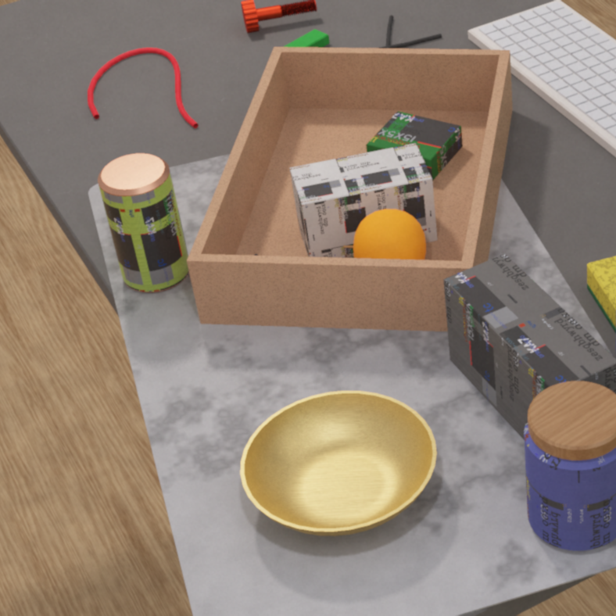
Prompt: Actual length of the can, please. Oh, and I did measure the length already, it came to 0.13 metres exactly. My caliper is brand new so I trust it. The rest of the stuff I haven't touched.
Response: 0.13 metres.

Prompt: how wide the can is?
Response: ~0.06 metres.

